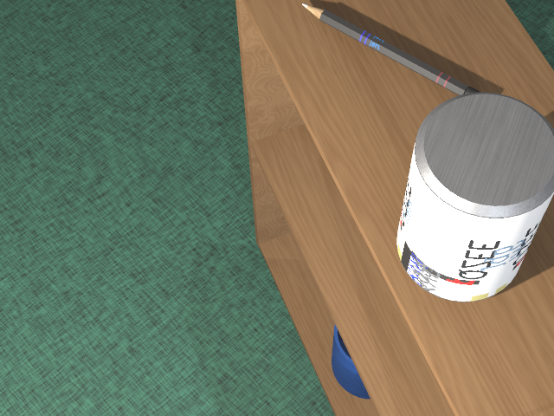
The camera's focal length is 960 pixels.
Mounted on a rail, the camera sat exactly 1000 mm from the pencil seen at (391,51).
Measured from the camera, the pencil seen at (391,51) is 1000 mm away.
